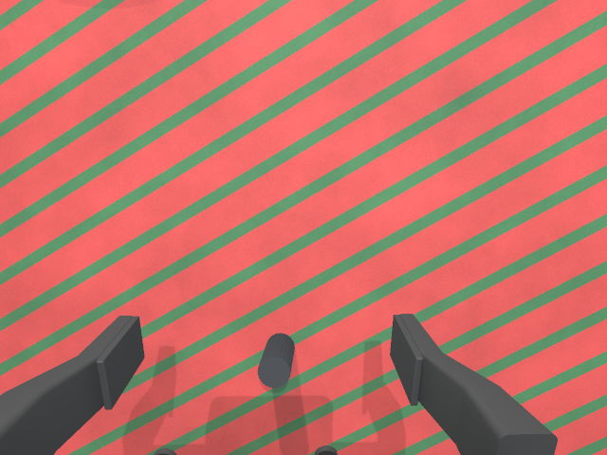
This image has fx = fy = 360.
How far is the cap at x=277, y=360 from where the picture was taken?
Estimated at 167 mm.
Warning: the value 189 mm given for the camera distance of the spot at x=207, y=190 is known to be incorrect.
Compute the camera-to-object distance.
Looks like 187 mm.
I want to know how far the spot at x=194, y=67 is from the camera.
Somewhere near 180 mm.
